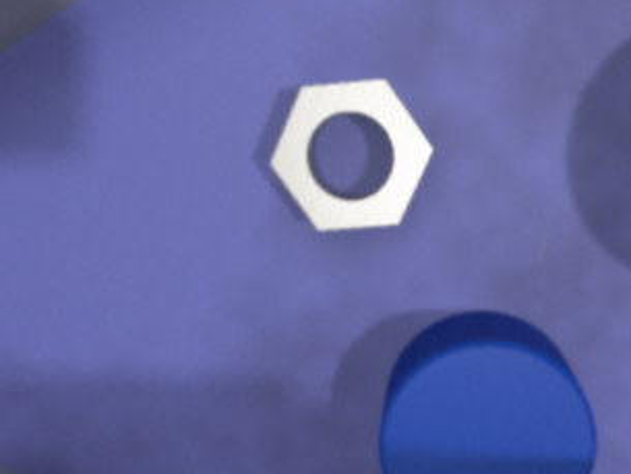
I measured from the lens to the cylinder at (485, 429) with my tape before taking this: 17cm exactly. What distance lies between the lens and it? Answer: 17cm
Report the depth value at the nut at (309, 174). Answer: 18.2cm
